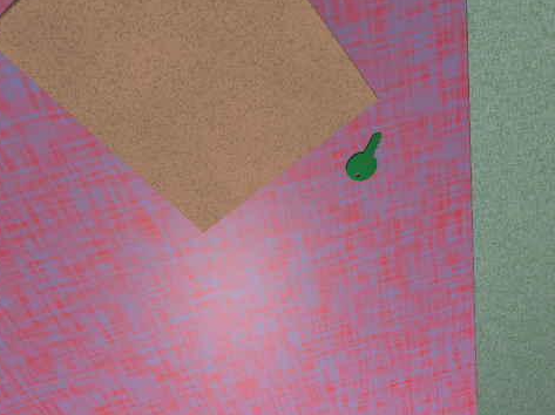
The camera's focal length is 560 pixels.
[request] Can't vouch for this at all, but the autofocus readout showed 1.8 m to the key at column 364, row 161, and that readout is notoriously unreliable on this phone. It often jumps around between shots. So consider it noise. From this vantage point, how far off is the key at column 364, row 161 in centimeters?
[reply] approximately 45.5 cm
